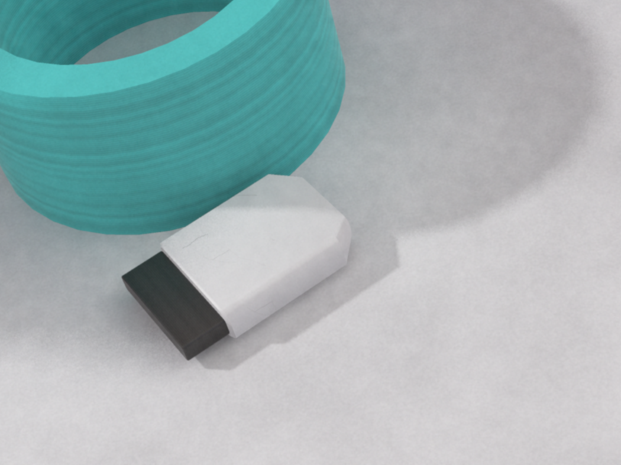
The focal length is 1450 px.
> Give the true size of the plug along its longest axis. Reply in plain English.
I'd say 51 mm.
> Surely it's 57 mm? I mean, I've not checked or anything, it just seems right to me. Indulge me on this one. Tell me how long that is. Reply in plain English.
Maybe 51 mm.
